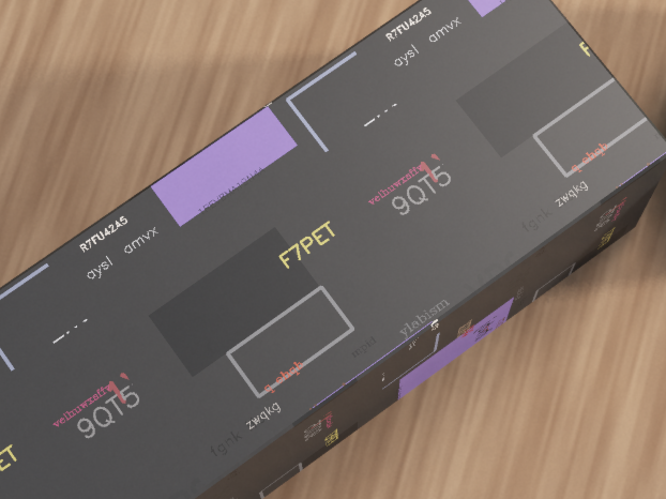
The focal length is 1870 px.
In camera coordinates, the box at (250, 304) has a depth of 44.3 cm.
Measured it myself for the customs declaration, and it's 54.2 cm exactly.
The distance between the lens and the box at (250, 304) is 54.2 cm.
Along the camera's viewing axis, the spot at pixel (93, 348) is 53.9 cm out.
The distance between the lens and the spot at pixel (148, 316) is 54.1 cm.
